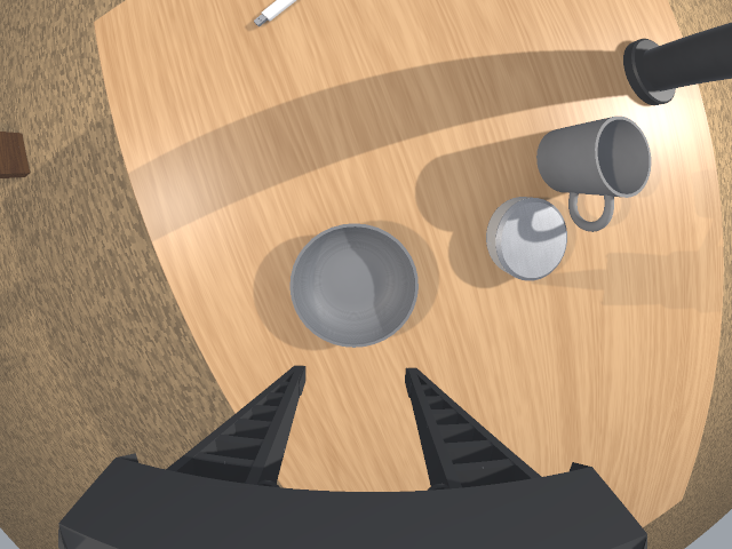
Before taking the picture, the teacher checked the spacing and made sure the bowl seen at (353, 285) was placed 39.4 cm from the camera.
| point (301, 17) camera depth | 32.5 cm. |
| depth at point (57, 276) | 122.3 cm. |
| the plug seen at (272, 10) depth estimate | 31.2 cm. |
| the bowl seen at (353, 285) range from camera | 39.4 cm. |
